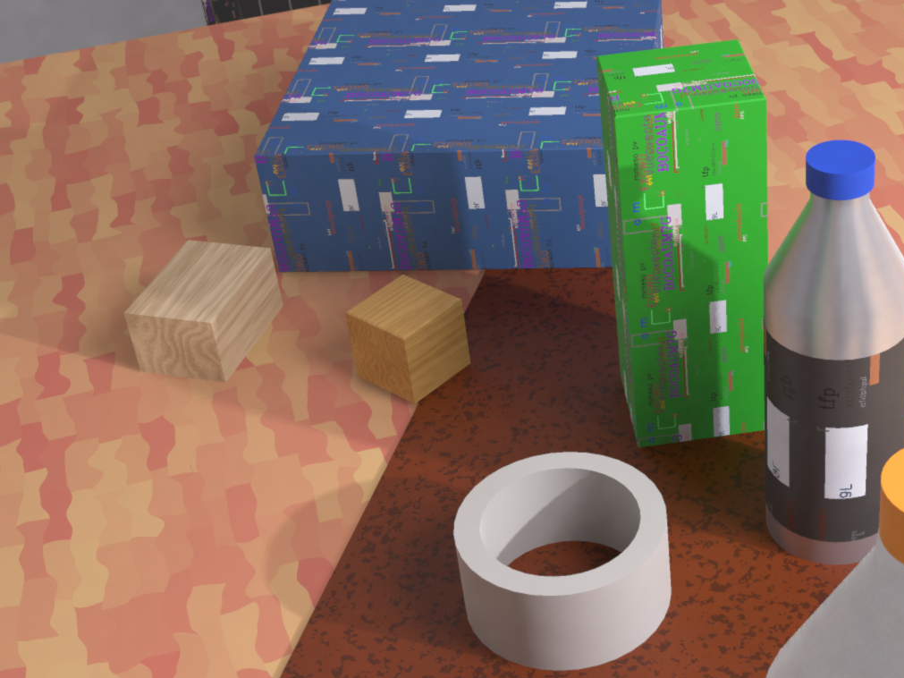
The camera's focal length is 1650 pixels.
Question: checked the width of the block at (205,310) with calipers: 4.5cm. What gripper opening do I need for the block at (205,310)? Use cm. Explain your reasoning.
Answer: True span ≈ 4.5 cm, as given
So the width is 4.5 cm.
